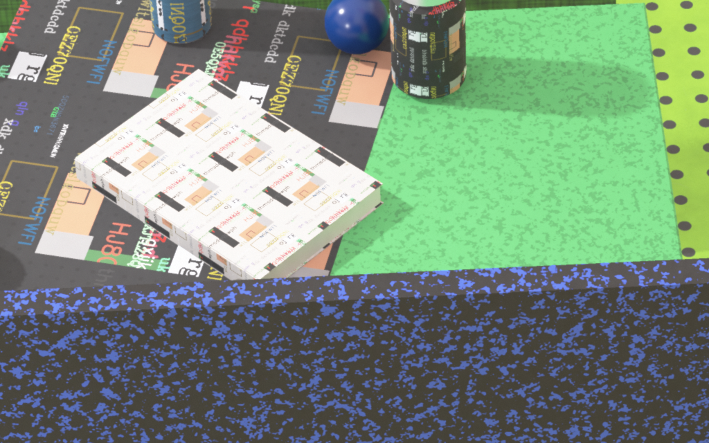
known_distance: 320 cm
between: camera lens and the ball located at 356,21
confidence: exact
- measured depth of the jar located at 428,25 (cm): 312
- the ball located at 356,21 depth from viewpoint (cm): 320
